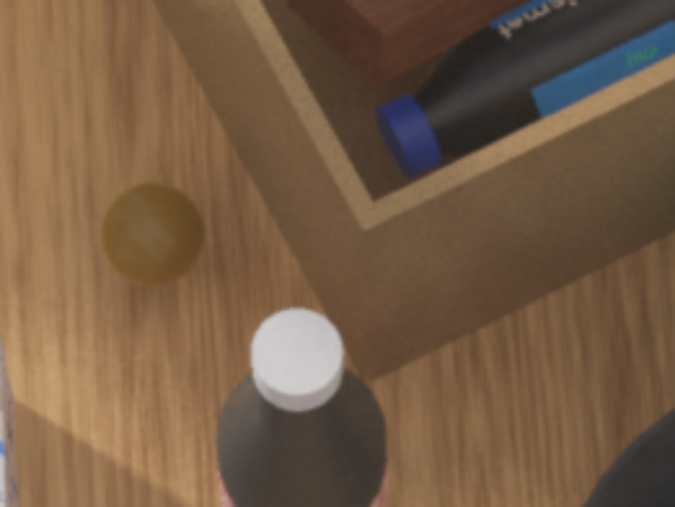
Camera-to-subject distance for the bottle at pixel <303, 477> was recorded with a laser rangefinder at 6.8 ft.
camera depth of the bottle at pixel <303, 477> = 6.8 ft
